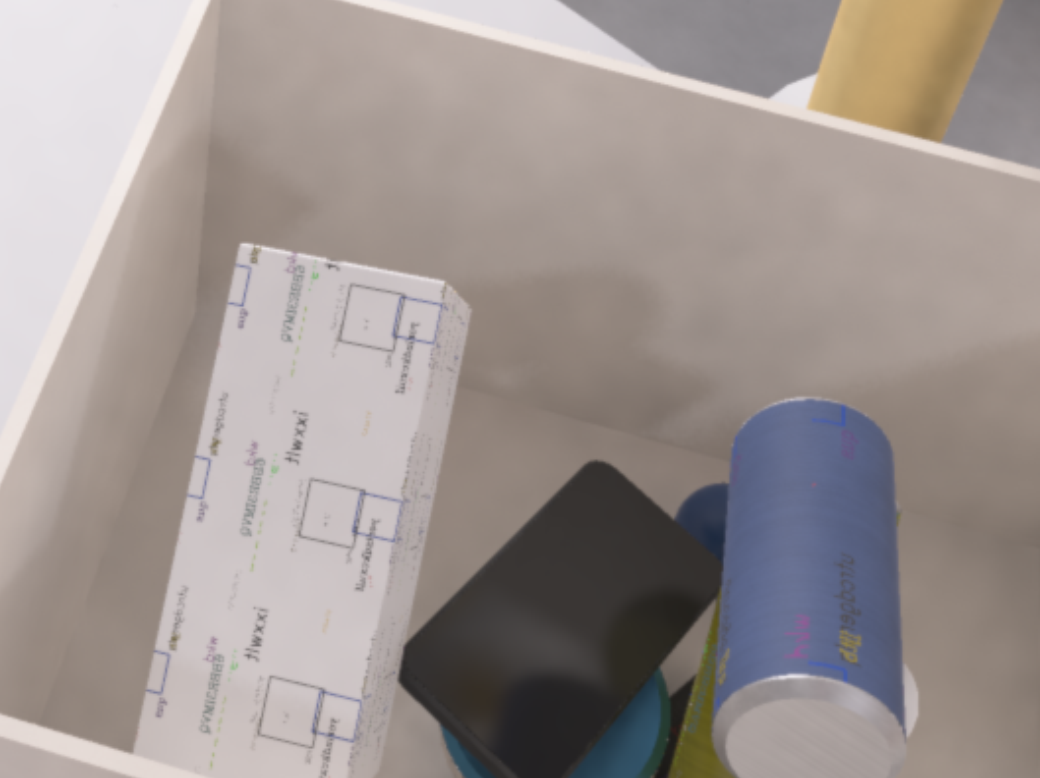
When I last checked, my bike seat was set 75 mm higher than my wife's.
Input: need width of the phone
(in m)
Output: 0.069
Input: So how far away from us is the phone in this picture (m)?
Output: 0.641
